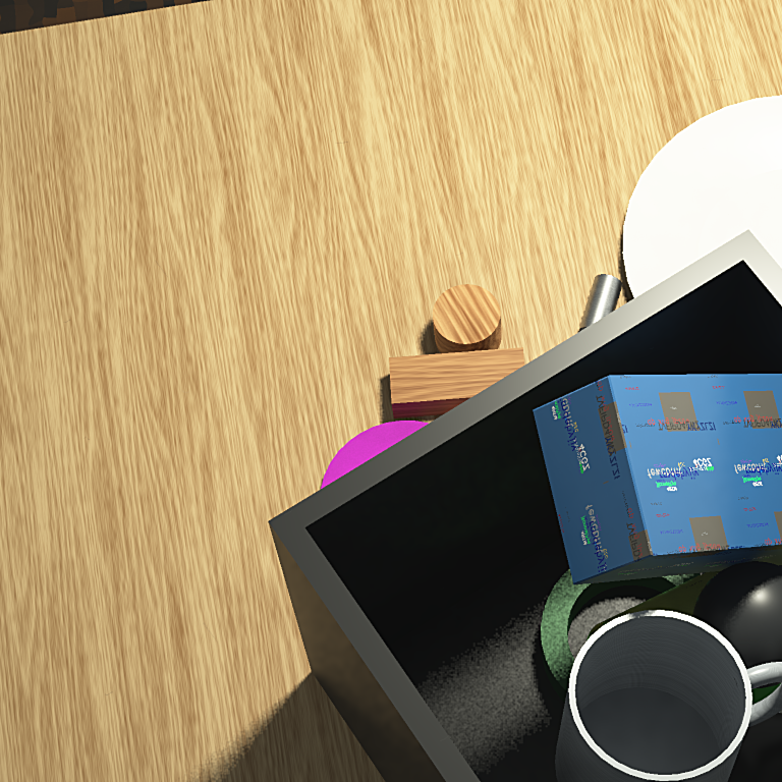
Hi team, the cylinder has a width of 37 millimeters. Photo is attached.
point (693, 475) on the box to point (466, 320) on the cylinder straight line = 276 millimeters.
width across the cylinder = 37 millimeters.
